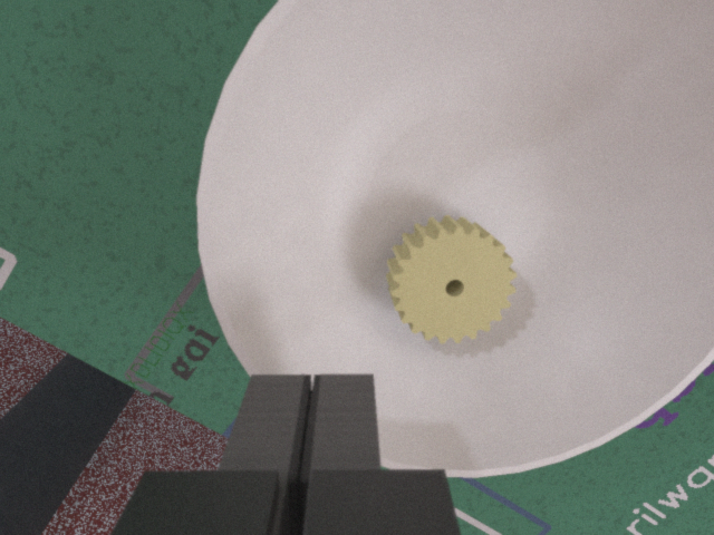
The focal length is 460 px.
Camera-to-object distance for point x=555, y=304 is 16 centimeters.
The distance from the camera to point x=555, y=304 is 16 centimeters.
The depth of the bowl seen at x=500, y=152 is 14.8 centimeters.
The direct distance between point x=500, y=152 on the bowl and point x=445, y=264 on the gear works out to 4.2 centimeters.
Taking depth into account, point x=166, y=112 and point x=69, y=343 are 9.1 centimeters apart.
